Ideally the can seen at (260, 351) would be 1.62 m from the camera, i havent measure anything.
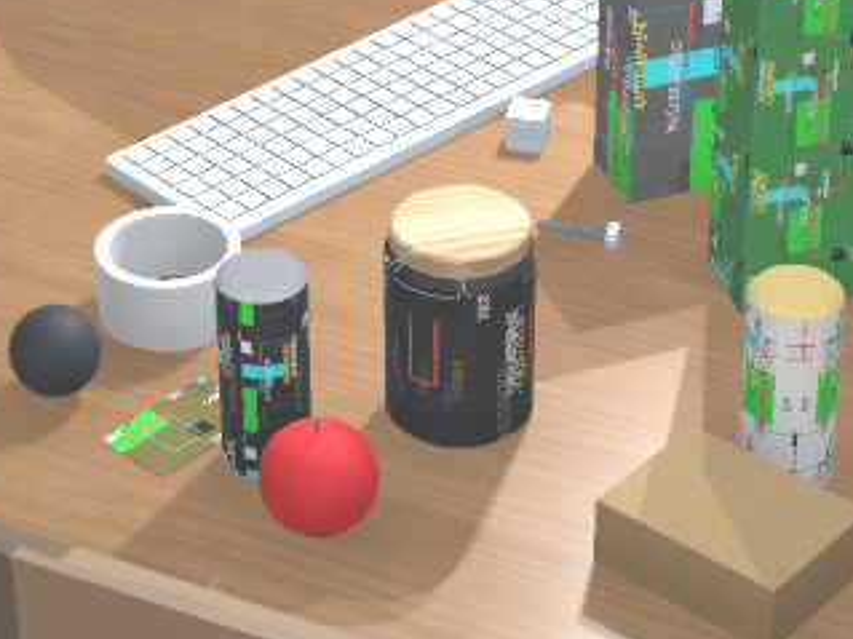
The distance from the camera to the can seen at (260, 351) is 1.7 m.
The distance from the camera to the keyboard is 2.08 m.
